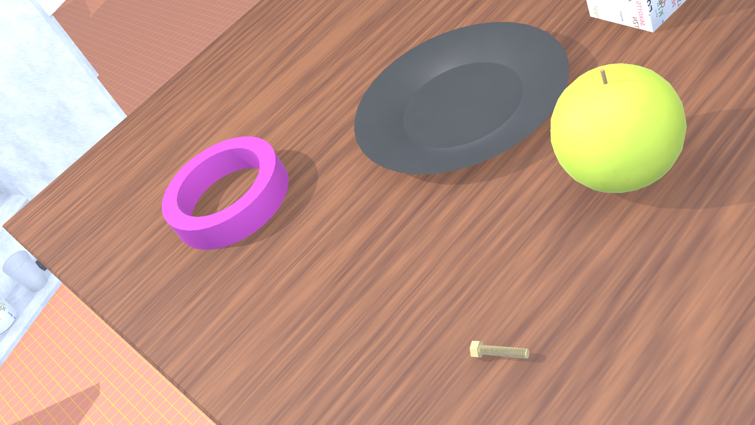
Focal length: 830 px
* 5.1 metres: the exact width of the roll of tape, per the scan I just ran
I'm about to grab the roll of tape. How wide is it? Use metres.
It looks closer to 0.1 metres, so I'd double-check that 5.1 metres.
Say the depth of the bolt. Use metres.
Somewhere near 0.481 metres.
